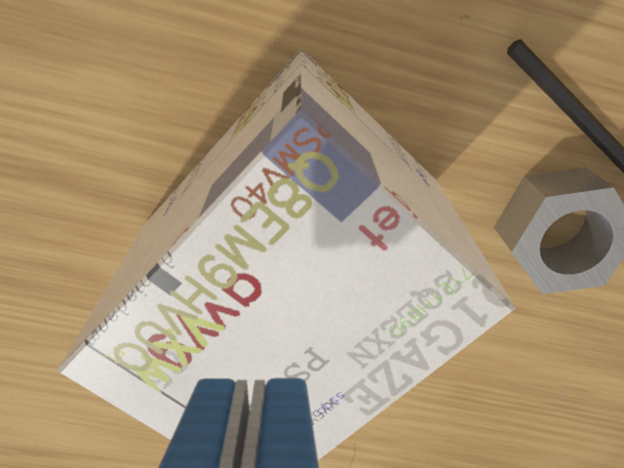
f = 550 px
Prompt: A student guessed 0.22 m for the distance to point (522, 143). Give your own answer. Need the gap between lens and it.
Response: Roughly 0.163 m.

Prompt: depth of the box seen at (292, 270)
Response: Roughly 0.1 m.

